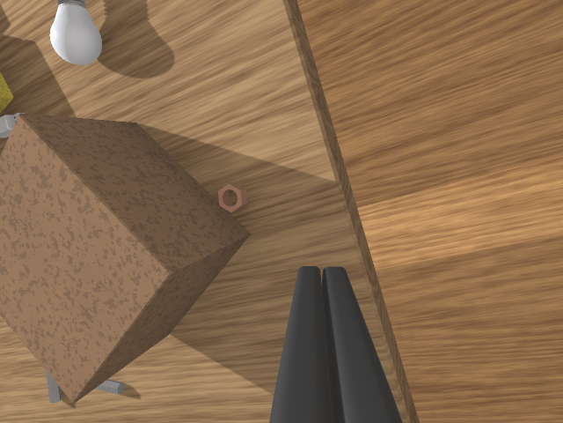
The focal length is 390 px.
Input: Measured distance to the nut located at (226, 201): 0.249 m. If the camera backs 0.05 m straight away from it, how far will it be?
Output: 0.299 m
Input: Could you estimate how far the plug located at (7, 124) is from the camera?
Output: 0.297 m
